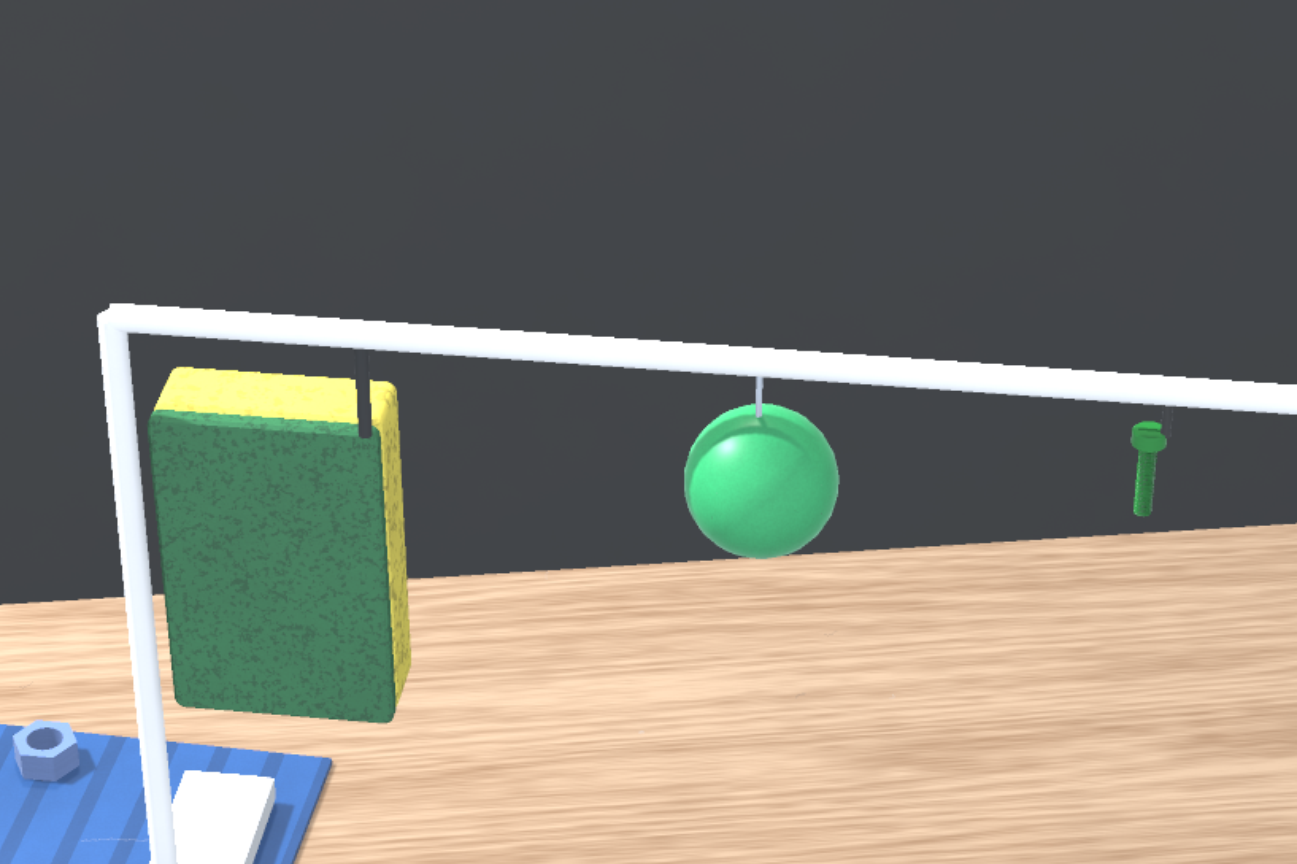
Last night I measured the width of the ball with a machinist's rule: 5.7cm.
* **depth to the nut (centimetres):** 165.3
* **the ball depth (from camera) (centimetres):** 134.8
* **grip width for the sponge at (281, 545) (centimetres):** 9.6
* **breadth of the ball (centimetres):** 5.7
